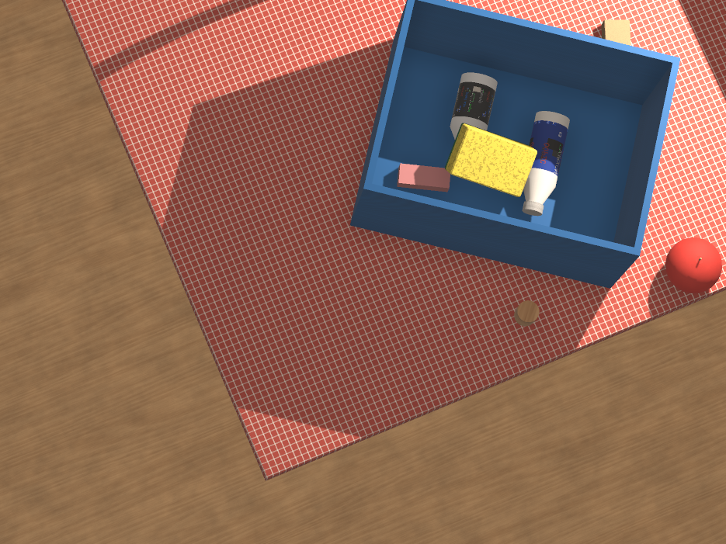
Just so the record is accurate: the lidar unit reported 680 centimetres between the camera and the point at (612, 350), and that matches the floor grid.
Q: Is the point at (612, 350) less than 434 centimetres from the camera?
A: Nope
